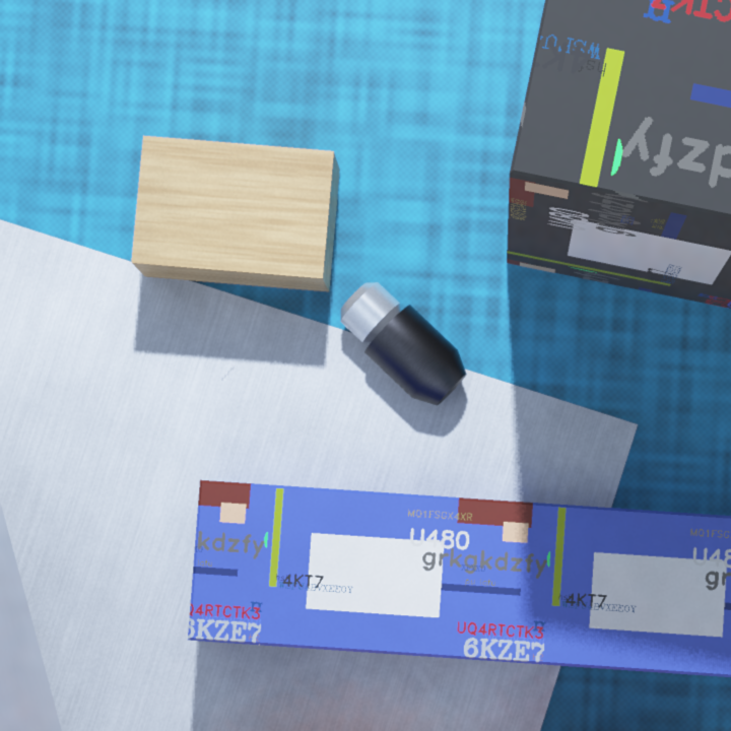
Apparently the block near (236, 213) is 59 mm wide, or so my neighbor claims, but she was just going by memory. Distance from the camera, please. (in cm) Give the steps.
Actual size ≈ 5.8 cm
Endpoints: (137, 205), (334, 221)
Size in the image = √((334 - 137)² + (221 - 205)²) = 198 px
Focal length ≈ 2920 px
Depth = focal length · actual size / size in the image = 2920 · 5.8 / 198 = 85.5 cm
